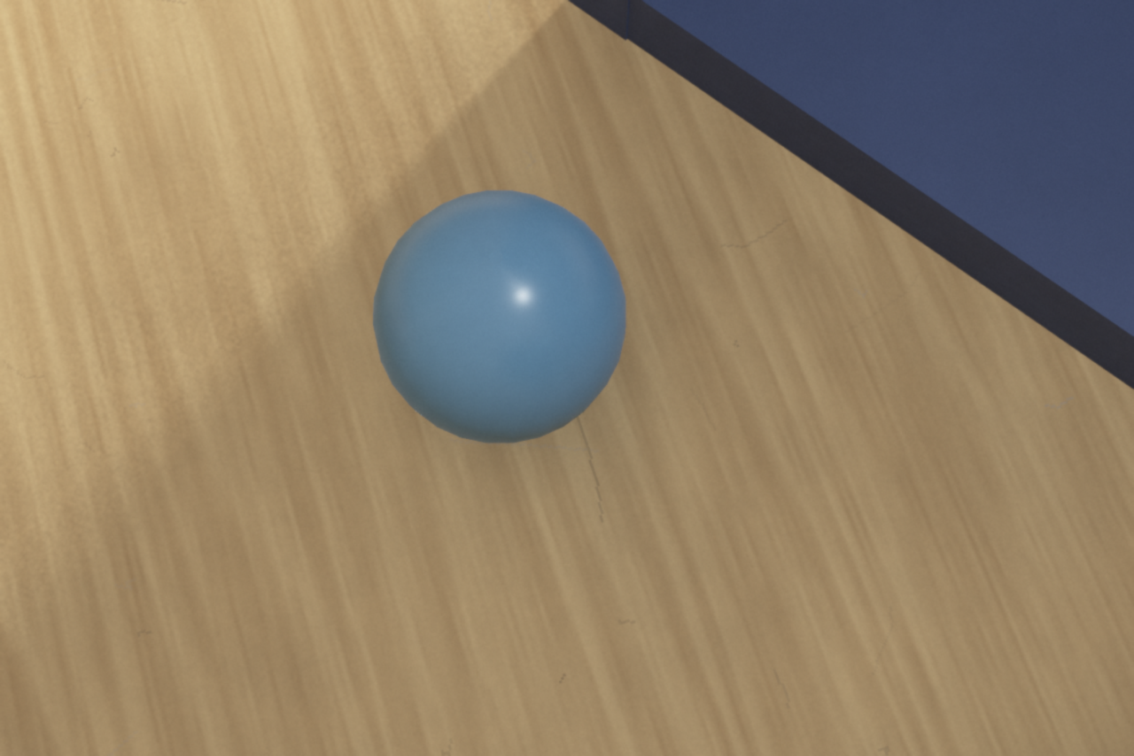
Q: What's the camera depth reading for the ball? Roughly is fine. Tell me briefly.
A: I'd estimate 29cm.
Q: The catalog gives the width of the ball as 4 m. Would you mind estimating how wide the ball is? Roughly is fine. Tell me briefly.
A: I think there's been a mix-up: it looks like 4cm, not 4 m.
